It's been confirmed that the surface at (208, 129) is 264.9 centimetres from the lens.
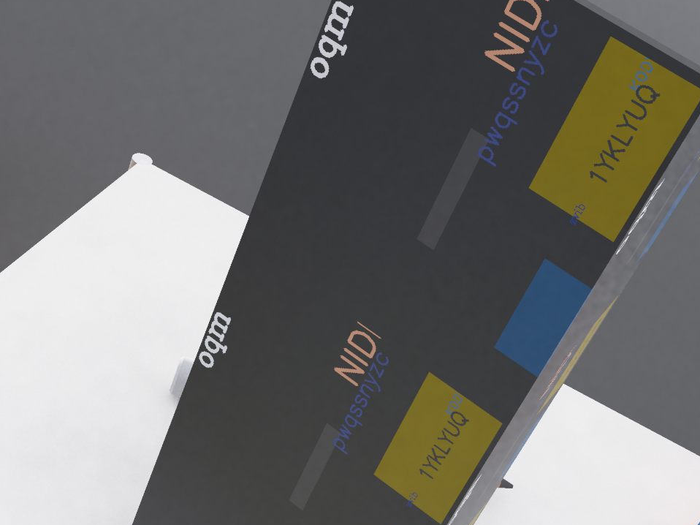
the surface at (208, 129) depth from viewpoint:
264.9 centimetres
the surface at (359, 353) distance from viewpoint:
19 centimetres
